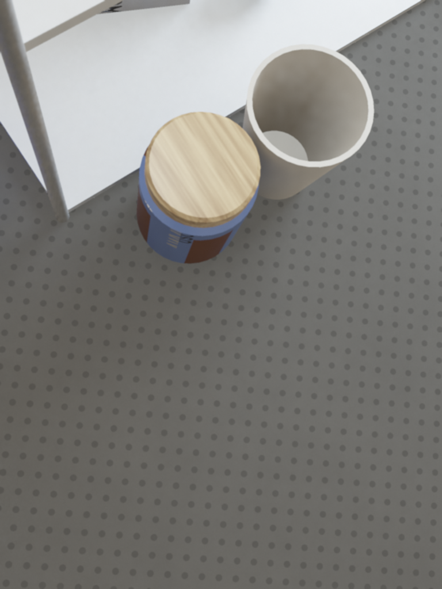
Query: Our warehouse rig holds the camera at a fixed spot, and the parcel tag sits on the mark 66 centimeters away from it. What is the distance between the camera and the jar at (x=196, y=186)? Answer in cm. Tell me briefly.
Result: Close to 37 centimeters.
